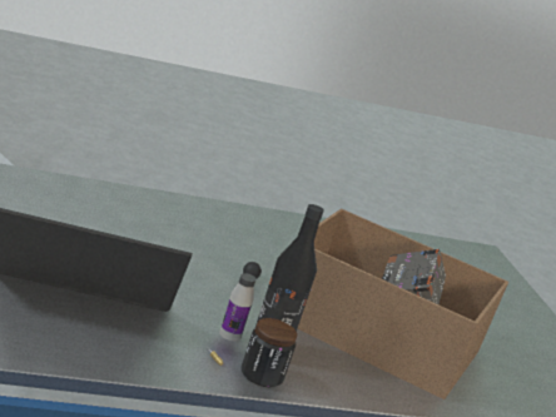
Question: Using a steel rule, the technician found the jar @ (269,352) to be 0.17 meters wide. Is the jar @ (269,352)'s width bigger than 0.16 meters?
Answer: Yep

